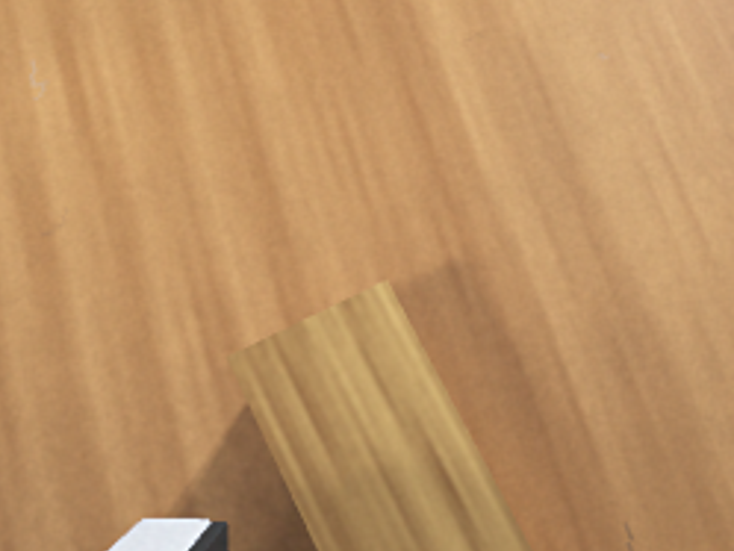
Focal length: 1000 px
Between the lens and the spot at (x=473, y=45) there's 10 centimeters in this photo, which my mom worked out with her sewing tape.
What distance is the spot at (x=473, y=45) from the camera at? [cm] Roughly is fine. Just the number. 10
